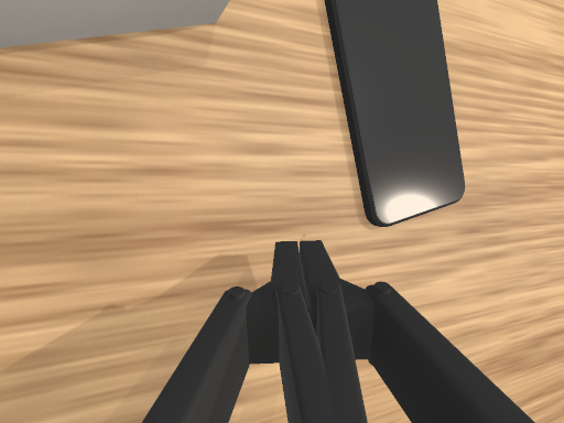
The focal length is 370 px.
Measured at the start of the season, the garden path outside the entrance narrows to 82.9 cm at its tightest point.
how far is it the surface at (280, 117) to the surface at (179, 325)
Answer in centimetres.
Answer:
10.1
